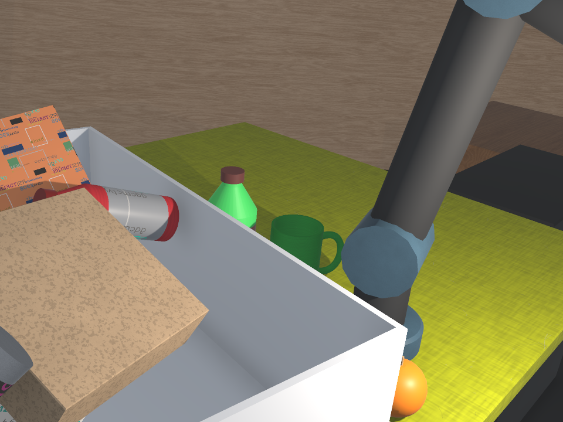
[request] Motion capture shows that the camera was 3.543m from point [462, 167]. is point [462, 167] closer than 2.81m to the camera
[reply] no
